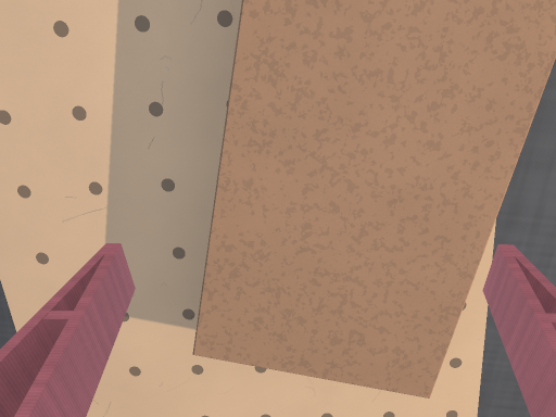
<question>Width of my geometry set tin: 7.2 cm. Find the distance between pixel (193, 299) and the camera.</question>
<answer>The range from the camera to pixel (193, 299) is 25.9 cm.</answer>
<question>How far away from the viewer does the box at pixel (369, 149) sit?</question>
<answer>The distance between the lens and the box at pixel (369, 149) is 19.5 cm.</answer>
